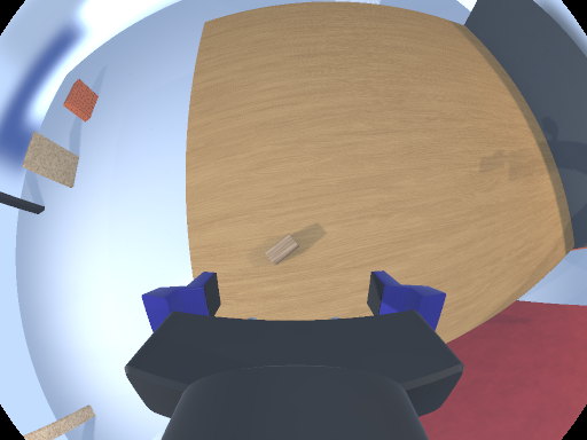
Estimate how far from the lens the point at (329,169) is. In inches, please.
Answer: The z-distance from the camera to the point at (329,169) is 14.9in.
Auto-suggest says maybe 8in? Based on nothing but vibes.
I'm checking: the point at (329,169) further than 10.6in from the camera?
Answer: Yep
